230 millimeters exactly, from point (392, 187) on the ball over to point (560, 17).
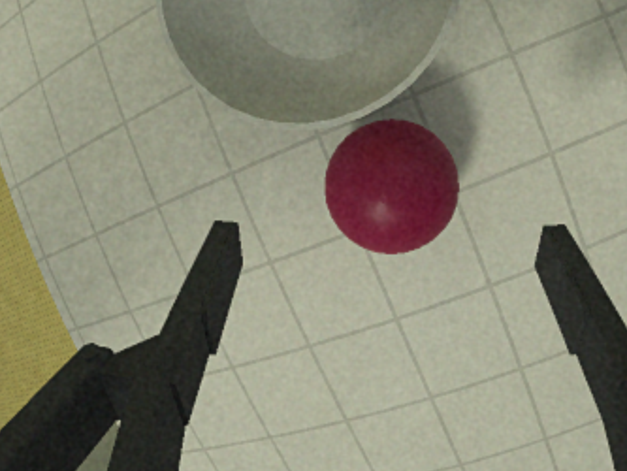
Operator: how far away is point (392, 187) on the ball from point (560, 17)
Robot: 230 millimeters.
